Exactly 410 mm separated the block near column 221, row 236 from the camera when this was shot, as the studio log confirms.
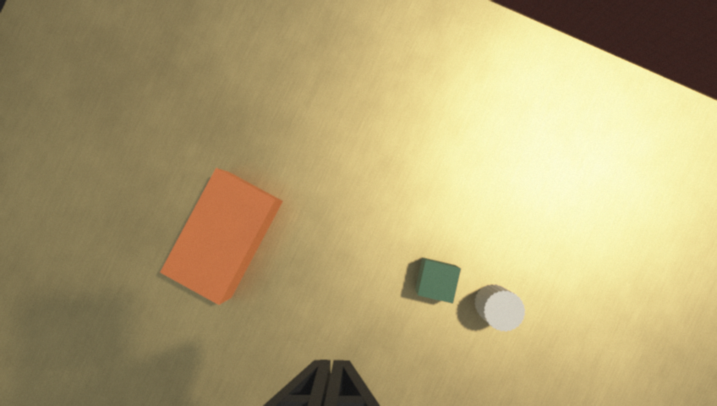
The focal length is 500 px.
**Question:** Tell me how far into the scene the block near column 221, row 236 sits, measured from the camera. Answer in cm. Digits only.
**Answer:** 41

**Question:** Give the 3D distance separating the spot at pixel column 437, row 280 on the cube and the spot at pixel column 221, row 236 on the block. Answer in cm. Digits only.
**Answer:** 18.1

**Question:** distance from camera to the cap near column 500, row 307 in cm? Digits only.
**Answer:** 39.5

